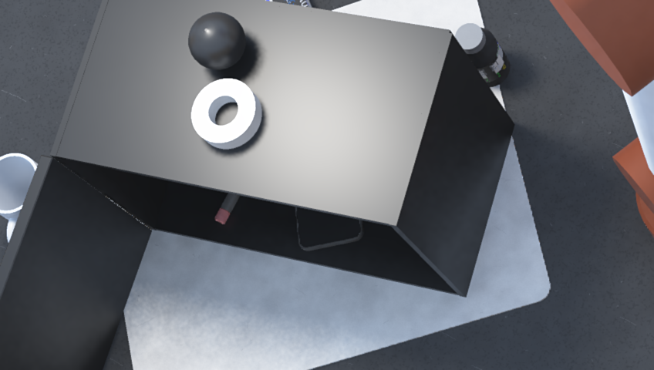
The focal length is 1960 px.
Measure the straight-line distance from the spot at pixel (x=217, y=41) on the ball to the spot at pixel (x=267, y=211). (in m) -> 0.31 m
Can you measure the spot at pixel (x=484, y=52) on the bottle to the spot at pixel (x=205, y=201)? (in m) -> 0.36 m
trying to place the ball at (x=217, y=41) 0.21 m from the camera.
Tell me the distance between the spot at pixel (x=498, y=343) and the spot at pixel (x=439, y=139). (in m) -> 0.26 m
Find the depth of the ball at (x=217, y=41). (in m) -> 1.89 m
